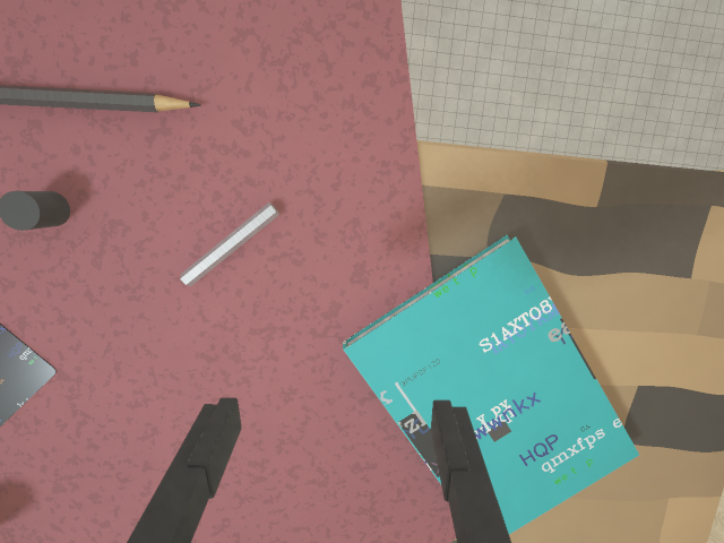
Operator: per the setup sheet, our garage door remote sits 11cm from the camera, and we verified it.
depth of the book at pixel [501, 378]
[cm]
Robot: 24
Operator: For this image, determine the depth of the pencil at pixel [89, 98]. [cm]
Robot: 19.7
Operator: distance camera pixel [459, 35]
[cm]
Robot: 101.6
